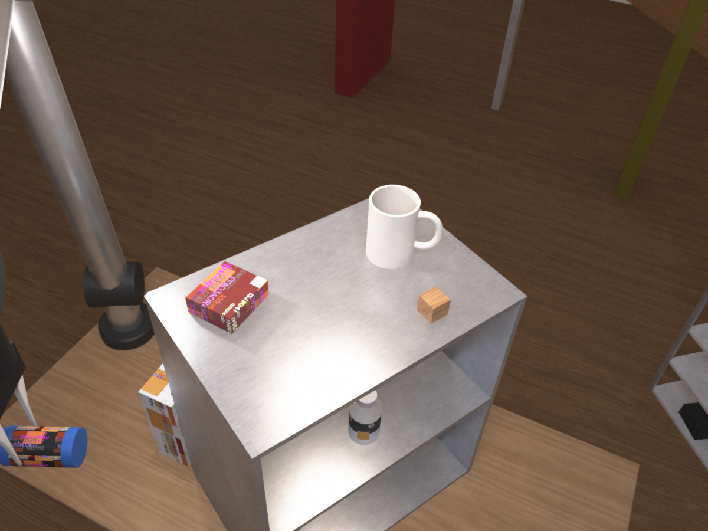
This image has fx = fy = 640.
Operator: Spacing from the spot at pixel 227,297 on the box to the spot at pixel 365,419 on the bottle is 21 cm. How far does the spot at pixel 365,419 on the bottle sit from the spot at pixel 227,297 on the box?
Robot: 21 cm
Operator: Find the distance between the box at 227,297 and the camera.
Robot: 62.8 cm
